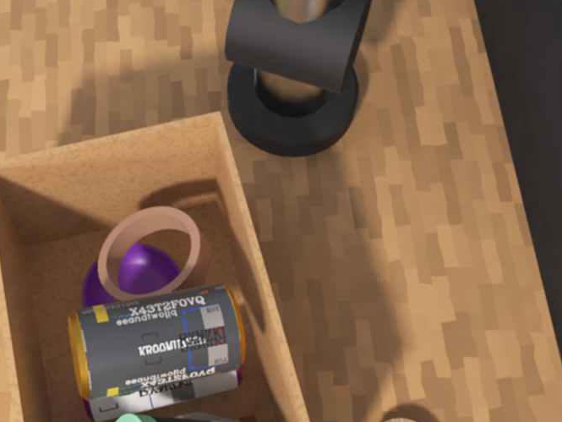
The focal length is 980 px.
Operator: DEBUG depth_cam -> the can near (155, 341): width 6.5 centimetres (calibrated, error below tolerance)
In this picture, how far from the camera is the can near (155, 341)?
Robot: about 71.6 centimetres
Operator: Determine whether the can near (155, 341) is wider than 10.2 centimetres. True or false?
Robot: false
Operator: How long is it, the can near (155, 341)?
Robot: about 12.7 centimetres
